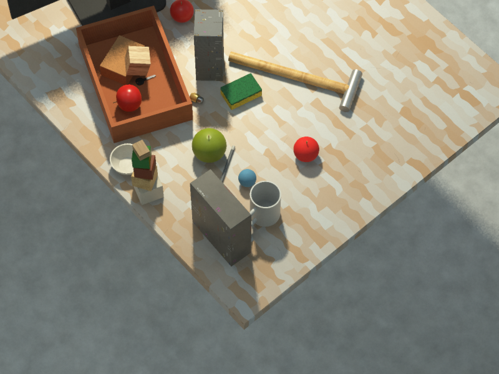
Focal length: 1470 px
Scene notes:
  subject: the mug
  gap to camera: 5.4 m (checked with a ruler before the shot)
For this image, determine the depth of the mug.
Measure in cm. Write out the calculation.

Distance from the camera = 540.0 cm (from the question)
There's nothing to calculate: the depth is 540.0 cm.
